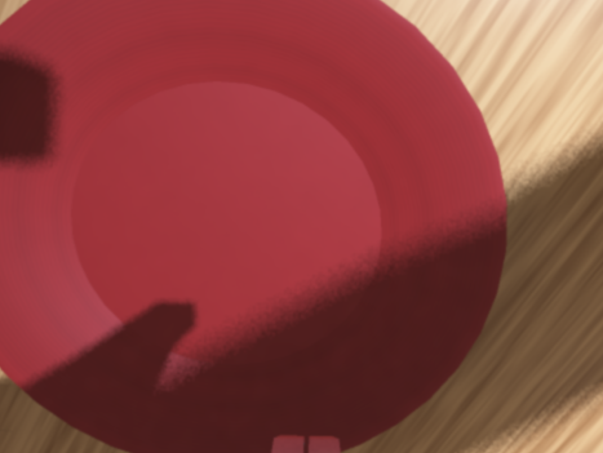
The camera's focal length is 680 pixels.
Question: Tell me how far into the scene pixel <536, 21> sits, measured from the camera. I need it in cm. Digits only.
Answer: 23.7

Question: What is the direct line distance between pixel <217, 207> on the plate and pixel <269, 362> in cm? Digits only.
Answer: 7.4

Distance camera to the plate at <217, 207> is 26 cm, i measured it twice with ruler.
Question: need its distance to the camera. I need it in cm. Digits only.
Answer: 26

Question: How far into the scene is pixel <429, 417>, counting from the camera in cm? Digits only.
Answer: 30.3

